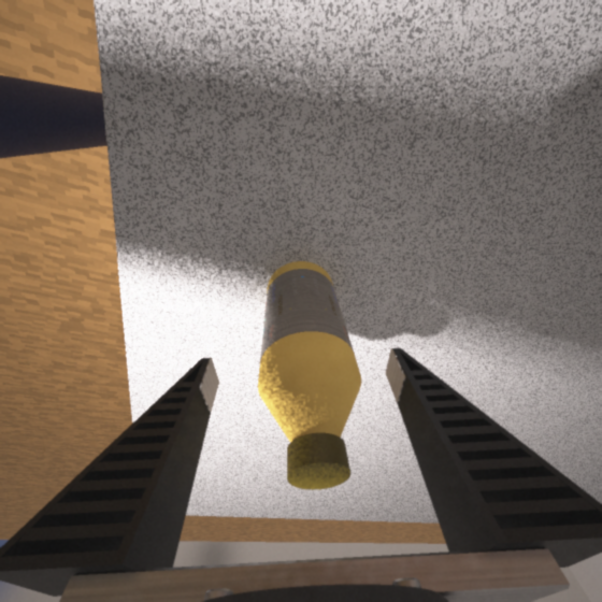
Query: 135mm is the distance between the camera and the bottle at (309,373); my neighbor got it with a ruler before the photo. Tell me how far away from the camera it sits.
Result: That's 135mm.
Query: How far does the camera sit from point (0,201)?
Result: Depth: 877mm.
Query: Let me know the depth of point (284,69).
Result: It's 157mm away.
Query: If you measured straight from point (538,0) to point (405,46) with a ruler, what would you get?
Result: I get 76mm.
